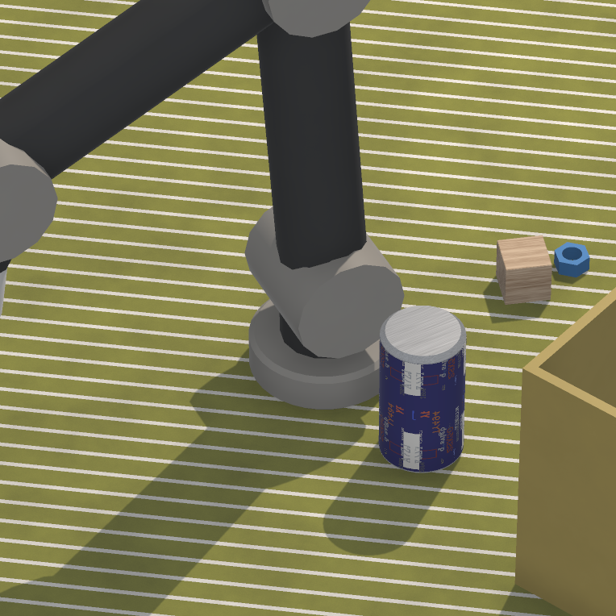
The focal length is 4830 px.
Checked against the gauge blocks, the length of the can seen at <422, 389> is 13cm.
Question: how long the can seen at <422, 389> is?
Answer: It's 13cm, as stated.

